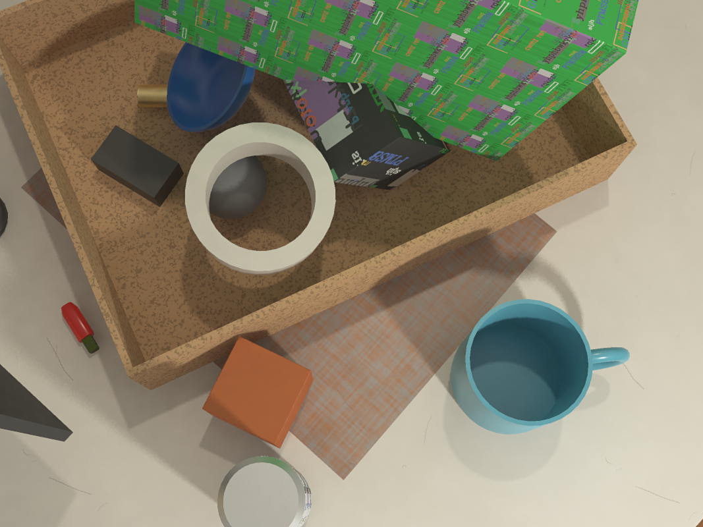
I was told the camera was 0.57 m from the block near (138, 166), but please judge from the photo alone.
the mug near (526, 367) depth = 0.69 m.
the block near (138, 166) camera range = 0.71 m.
